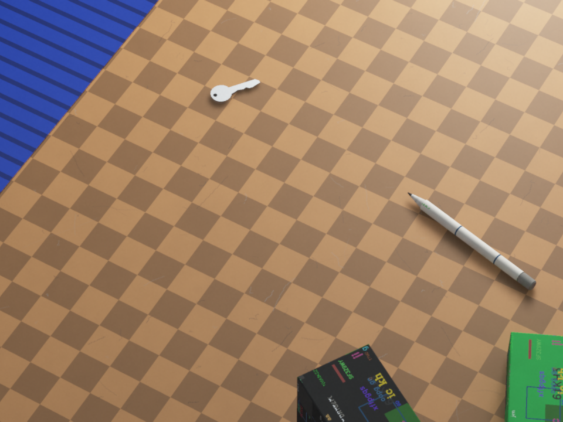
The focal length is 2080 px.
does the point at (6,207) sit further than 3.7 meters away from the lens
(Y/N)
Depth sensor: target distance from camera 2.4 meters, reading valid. N.
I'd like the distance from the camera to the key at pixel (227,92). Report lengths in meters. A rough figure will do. 2.5
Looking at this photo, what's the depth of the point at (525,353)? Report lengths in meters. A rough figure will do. 2.2
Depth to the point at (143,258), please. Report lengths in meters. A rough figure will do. 2.4
